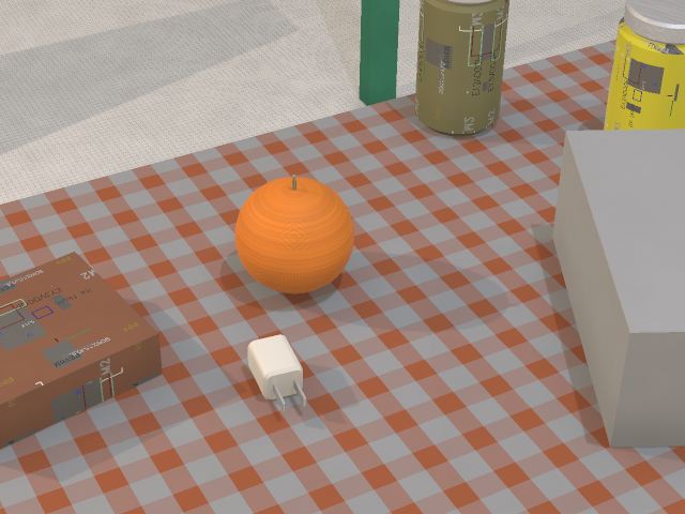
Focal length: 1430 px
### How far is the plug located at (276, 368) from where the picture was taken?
83 cm

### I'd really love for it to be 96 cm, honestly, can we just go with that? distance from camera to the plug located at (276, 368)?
83 cm

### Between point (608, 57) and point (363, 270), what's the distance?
36 cm

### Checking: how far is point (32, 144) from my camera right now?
234 cm

